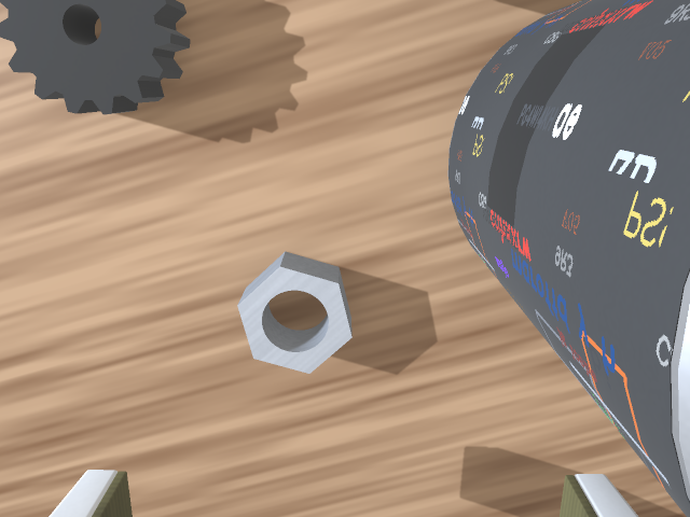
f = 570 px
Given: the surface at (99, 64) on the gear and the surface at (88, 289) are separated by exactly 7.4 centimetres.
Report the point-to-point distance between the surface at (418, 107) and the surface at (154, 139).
around 8 centimetres
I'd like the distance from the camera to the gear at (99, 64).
around 14.8 centimetres
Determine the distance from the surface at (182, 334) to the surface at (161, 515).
around 7.4 centimetres
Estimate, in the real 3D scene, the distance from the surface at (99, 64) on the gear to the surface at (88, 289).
7.4 centimetres
